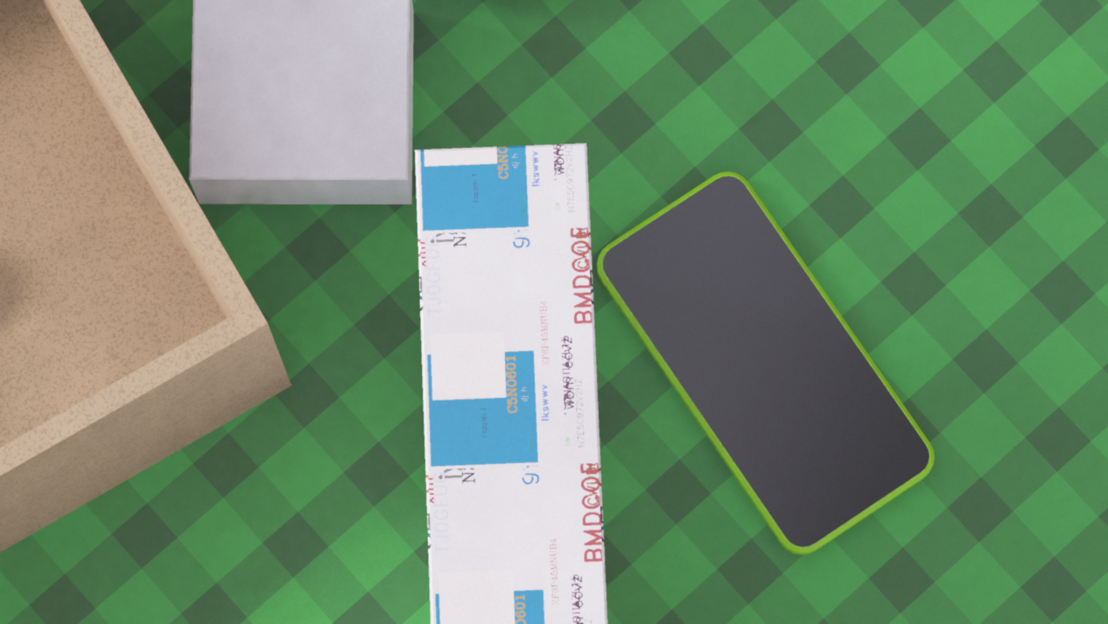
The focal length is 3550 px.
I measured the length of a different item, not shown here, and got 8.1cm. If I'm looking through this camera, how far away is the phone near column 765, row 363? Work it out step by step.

Physical size ≈ 14.1 cm
Opposite edges: (661, 210), (869, 513)
Size in the image = √((869 - 661)² + (513 - 210)²) = 368 px
Distance from the camera = focal length · physical size / size in the image = 3550 · 14.1 / 368 = 136.0 cm
